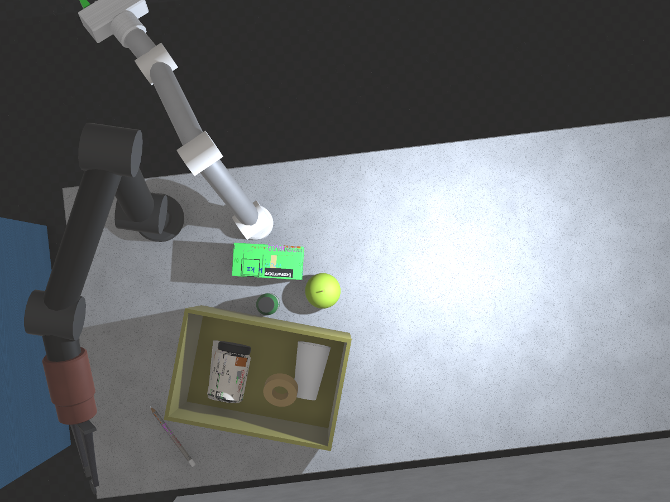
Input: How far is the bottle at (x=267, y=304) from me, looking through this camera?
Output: Roughly 1.9 m.
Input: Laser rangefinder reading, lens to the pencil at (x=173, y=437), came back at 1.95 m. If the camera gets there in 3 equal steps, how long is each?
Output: That comes to 0.65 m.
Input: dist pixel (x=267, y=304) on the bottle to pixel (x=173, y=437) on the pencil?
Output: I get 0.33 m.
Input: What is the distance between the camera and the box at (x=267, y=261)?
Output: It's 1.89 m away.
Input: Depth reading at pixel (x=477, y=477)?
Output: It's 2.65 m away.
